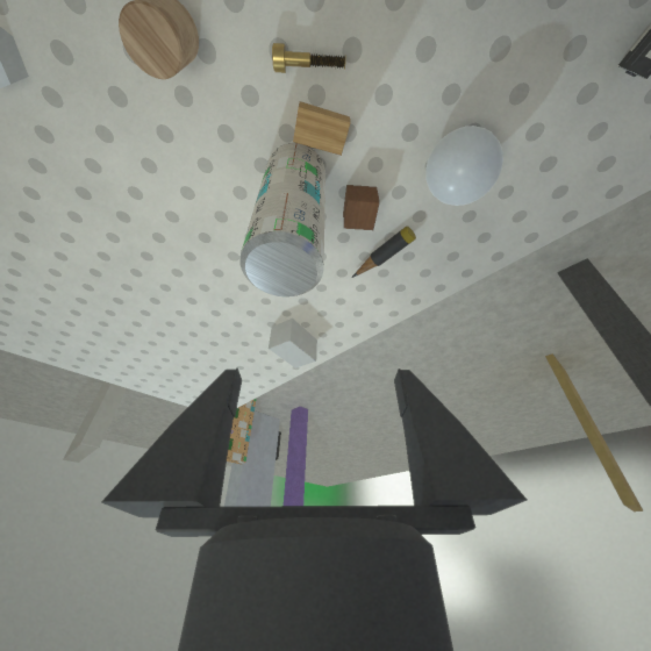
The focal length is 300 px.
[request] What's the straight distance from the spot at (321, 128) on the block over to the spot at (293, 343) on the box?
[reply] Close to 25.7 centimetres.
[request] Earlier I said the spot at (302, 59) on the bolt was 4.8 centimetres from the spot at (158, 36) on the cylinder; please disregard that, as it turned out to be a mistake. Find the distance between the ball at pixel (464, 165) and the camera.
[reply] It's roughly 21.6 centimetres from the lens.
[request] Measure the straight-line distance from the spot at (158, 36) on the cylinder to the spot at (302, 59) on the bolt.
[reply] roughly 8.7 centimetres
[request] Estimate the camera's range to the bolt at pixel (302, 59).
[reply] Maybe 20.2 centimetres.
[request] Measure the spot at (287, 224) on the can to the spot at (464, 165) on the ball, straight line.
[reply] It's about 14.1 centimetres.
